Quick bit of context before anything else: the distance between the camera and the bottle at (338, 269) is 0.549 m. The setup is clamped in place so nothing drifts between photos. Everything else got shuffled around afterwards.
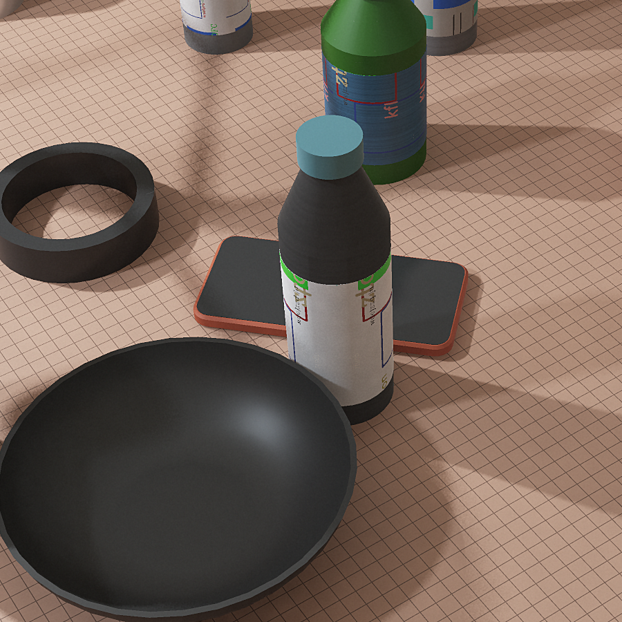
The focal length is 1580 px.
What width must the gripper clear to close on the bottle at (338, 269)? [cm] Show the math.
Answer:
Depth = 54.9 cm (your figure)
Edge pixels: (281, 271), (391, 268)
Span in pixels = sqrt((391 - 281)^2 + (271 - 268)^2) = 110 px
Real span = depth * span in pixels / focal length = 54.9 * 110 / 1580 = 3.8 cm
